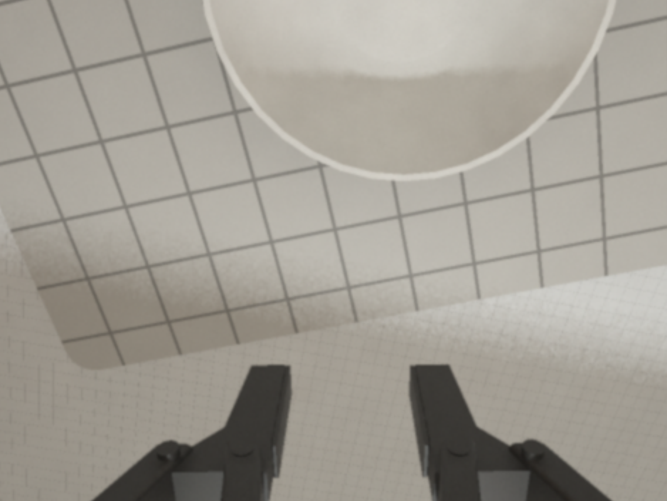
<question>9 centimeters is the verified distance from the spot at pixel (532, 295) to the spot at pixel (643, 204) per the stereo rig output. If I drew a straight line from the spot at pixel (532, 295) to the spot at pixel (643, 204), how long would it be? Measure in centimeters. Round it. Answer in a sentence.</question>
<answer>Measured in 3D, the distance from the spot at pixel (532, 295) to the spot at pixel (643, 204) is 9 centimeters.</answer>
